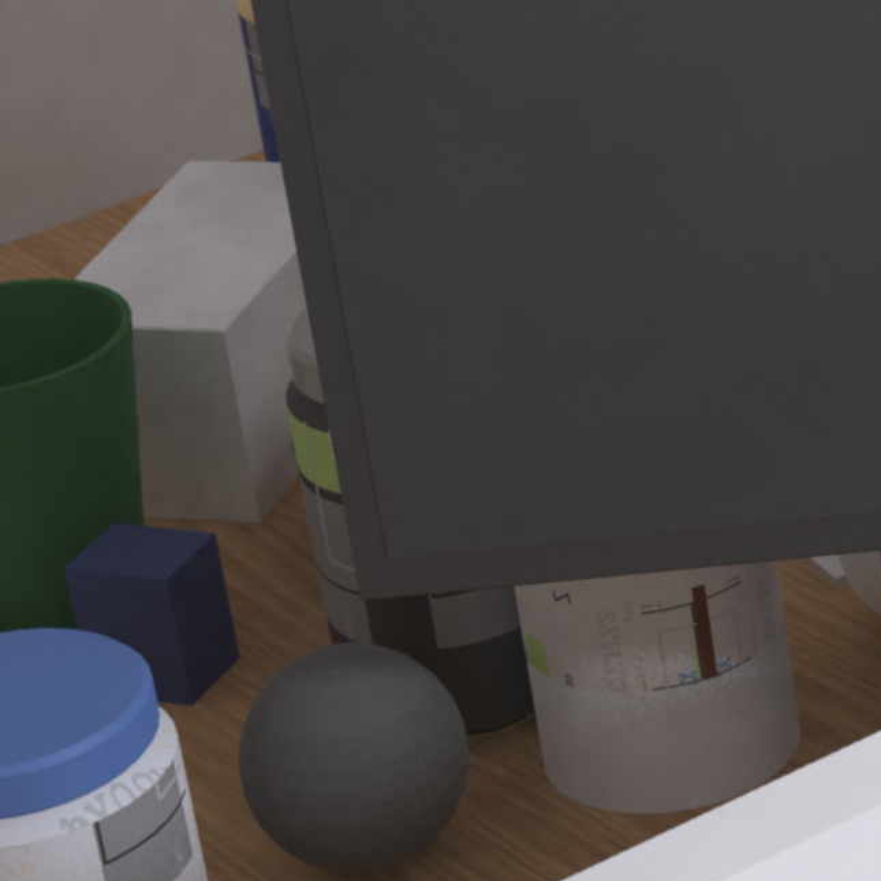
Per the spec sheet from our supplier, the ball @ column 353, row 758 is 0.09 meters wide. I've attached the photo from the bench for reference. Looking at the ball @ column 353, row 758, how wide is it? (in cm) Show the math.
Real span = 9.0 cm (from the question)
So the width is 9.0 cm.
